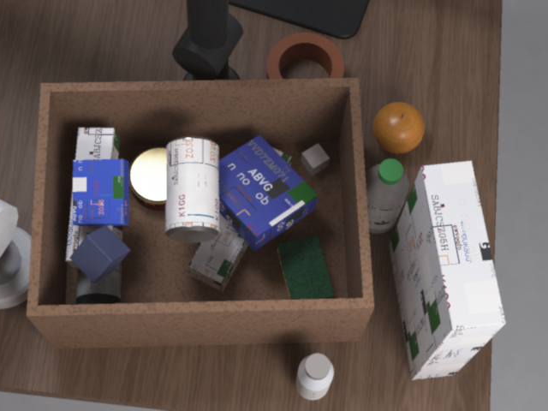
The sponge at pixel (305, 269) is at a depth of 1.296 metres.
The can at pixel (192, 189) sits 1.193 metres from the camera.
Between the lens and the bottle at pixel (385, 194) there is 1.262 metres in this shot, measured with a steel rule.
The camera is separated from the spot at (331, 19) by 1.488 metres.
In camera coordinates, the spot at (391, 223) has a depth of 1.356 metres.
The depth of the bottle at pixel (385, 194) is 1.262 metres.
